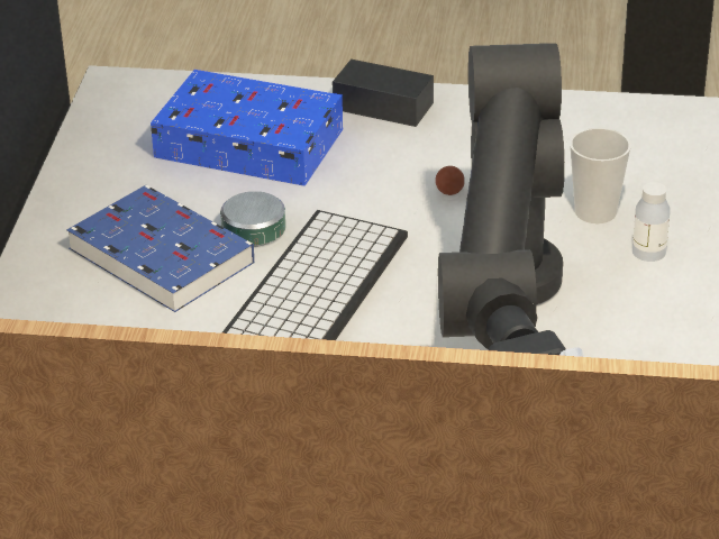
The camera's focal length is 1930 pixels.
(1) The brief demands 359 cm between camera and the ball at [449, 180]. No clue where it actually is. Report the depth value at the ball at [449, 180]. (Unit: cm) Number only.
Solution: 258
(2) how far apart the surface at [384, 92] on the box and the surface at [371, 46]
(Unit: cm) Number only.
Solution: 175
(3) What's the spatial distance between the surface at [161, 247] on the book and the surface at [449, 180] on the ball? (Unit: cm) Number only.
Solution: 40
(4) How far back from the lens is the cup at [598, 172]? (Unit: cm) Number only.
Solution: 249
